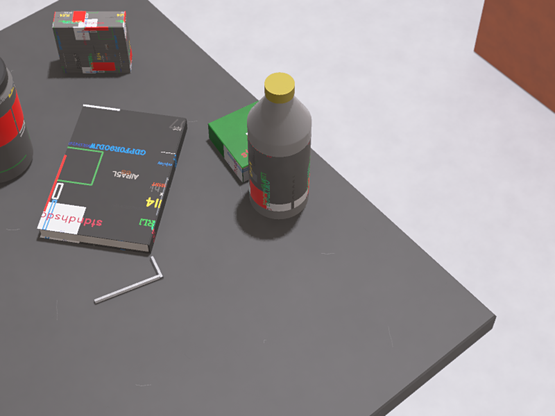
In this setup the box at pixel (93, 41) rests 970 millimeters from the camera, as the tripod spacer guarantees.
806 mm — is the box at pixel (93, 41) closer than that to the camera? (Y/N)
N
